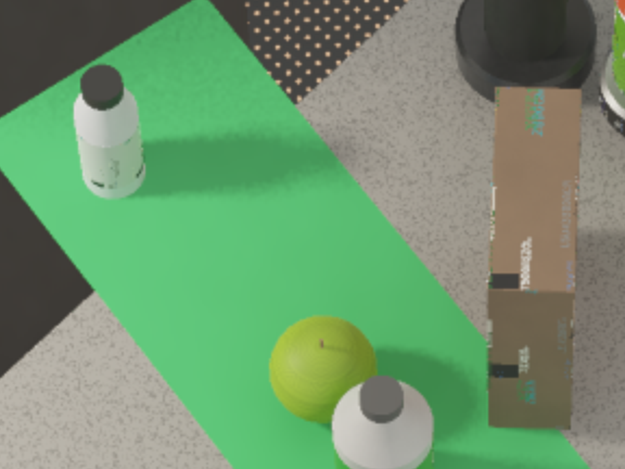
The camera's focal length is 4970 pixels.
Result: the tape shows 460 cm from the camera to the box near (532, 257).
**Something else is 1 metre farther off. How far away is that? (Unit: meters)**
5.6

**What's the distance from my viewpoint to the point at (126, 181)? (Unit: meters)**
4.95

